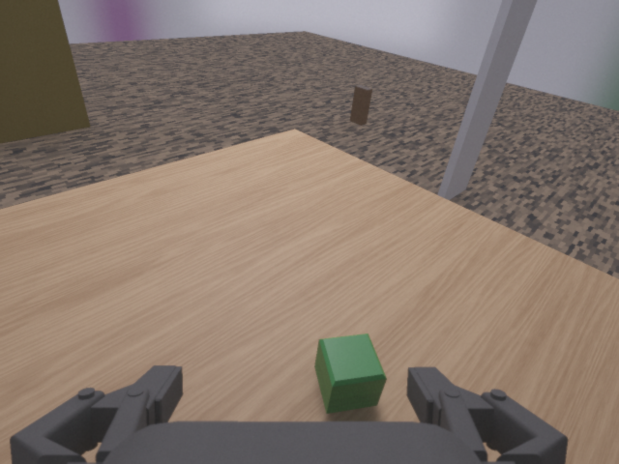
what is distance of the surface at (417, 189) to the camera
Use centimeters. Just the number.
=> 33.1
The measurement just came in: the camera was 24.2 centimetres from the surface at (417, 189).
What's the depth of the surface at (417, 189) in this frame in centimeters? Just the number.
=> 24.2
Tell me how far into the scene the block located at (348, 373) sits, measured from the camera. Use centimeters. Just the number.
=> 11
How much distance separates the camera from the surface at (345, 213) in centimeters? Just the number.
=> 21.2
